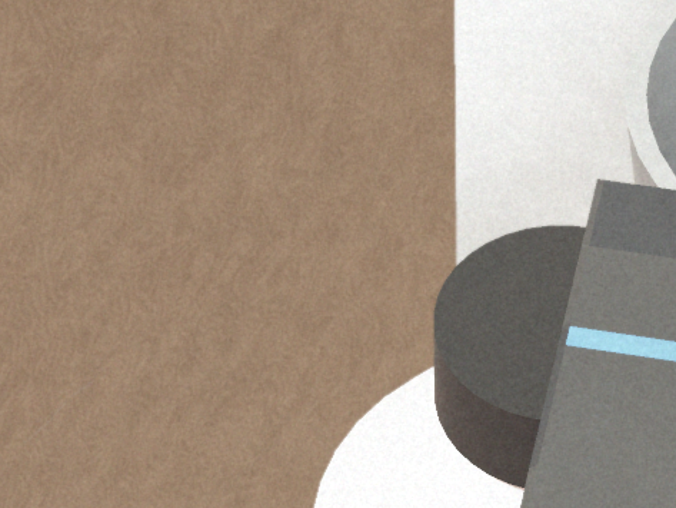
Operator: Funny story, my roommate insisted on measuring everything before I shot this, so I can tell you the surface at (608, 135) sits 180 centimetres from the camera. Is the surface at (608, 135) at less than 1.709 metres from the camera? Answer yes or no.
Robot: No
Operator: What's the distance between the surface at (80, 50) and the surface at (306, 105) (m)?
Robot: 0.155 metres
